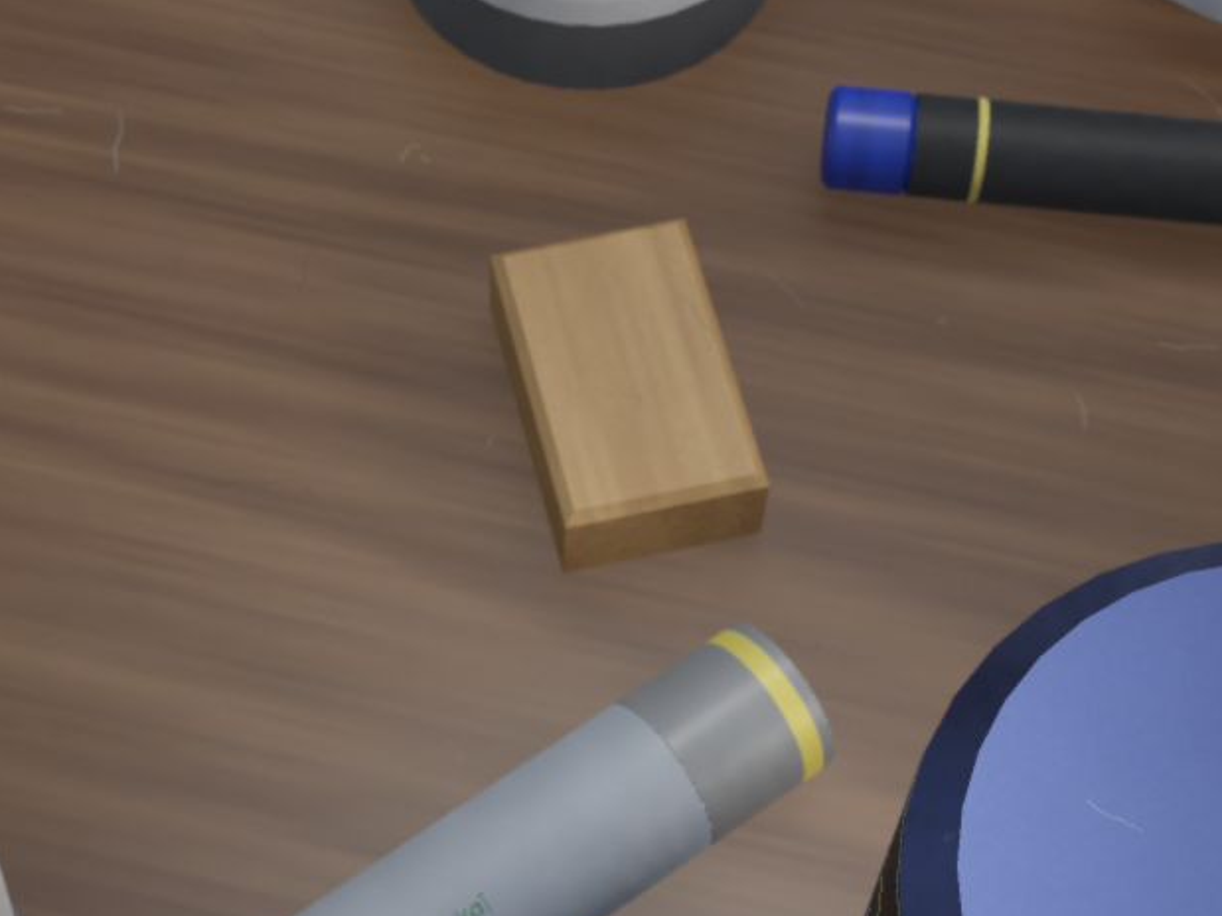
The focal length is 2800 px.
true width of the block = 0.028 meters
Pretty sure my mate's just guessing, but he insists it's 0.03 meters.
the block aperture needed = 0.028 meters
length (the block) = 0.044 meters
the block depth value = 0.362 meters
